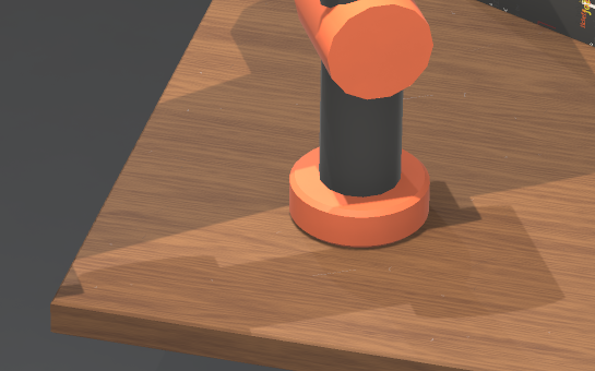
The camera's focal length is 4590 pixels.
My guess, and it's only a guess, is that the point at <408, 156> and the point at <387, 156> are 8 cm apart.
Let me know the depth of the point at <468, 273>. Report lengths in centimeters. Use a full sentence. Seen from the camera, the point at <468, 273> lies at a depth of 358 cm.
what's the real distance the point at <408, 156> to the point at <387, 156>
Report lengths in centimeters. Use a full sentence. The direct distance between the point at <408, 156> and the point at <387, 156> works out to 6 cm.
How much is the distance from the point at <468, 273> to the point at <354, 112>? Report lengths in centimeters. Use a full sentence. The distance from the point at <468, 273> to the point at <354, 112> is 15 cm.
